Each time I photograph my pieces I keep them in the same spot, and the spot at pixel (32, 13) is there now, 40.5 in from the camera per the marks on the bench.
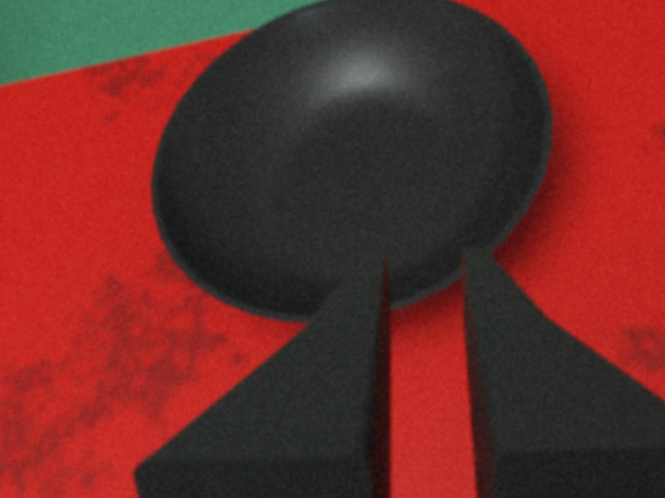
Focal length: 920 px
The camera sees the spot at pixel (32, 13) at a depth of 40.5 in.
